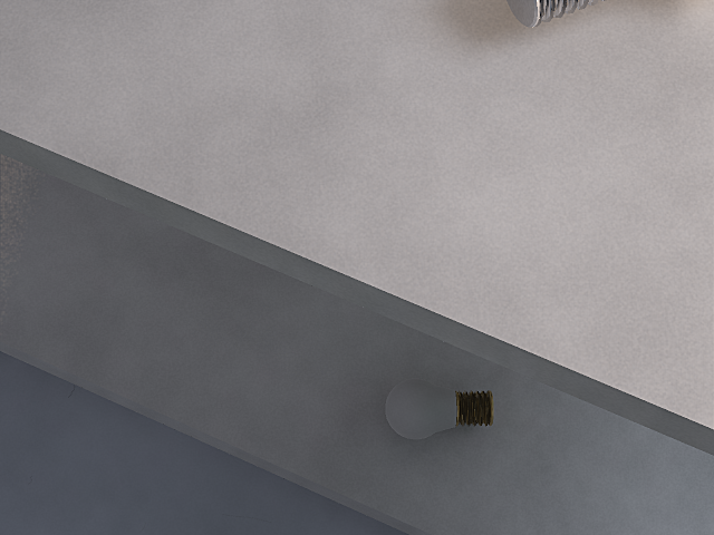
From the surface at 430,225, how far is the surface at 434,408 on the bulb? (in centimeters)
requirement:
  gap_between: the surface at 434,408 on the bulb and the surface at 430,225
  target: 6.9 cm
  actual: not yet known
roughly 18.9 cm
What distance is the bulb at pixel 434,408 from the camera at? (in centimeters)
roughly 49.1 cm
